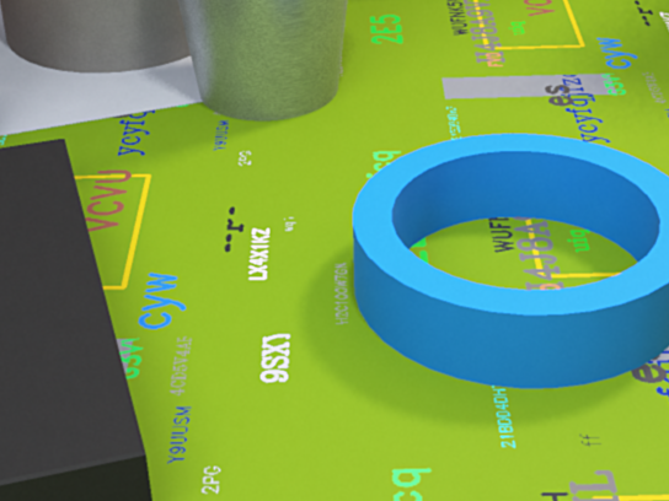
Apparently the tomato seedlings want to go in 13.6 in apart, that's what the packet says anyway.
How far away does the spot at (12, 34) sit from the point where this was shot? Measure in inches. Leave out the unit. 21.3
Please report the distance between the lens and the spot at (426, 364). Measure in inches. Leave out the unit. 14.4
